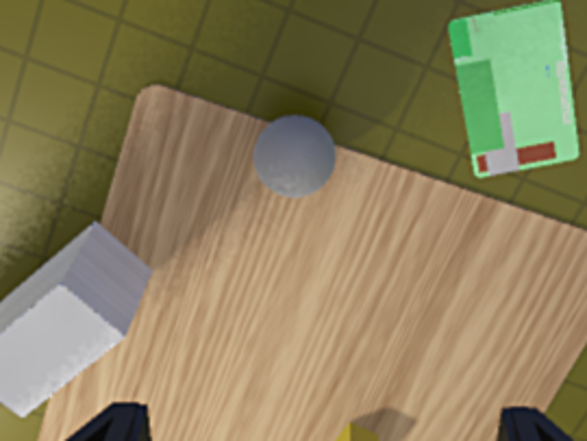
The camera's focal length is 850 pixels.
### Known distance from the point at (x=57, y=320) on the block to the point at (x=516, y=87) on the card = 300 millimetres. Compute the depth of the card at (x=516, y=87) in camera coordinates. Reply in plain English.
That's 491 millimetres.

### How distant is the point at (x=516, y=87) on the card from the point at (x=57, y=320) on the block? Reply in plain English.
It's 300 millimetres.

